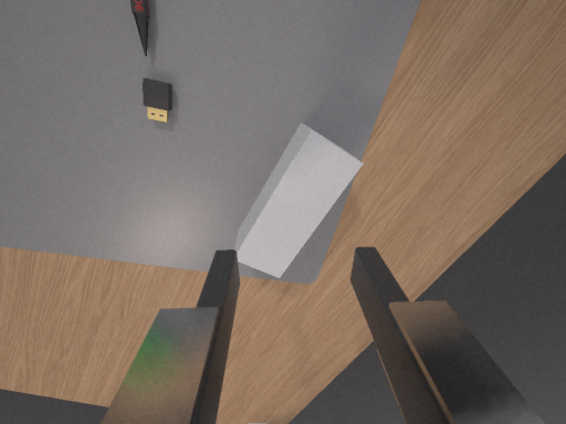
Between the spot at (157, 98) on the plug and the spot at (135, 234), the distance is 5.3 inches.
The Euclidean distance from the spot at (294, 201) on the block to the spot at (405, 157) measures 4.8 inches.
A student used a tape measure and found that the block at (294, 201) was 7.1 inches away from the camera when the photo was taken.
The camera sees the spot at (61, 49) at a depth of 6.6 inches.
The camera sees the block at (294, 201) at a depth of 7.1 inches.
